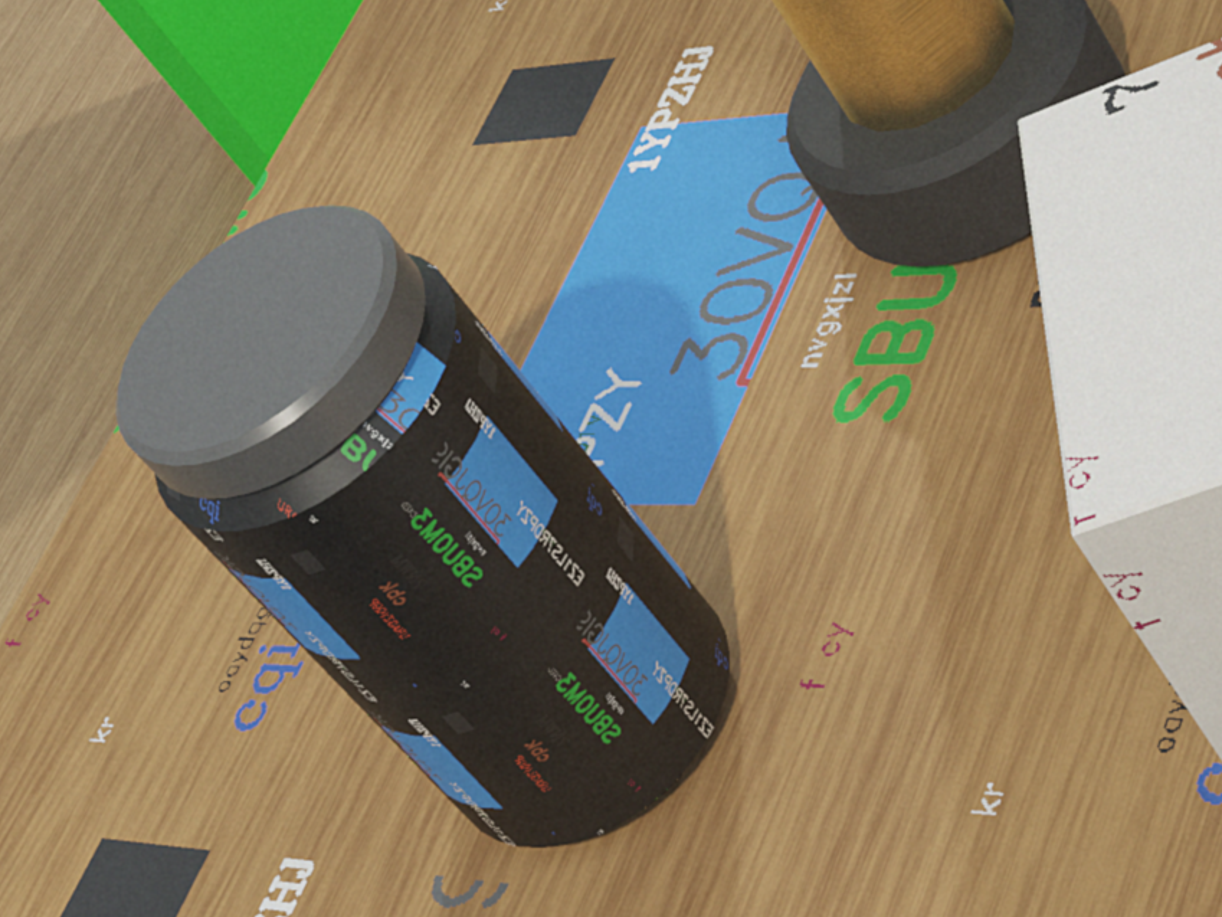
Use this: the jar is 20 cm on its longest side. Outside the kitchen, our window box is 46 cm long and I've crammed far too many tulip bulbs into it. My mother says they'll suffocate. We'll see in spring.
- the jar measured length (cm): 20
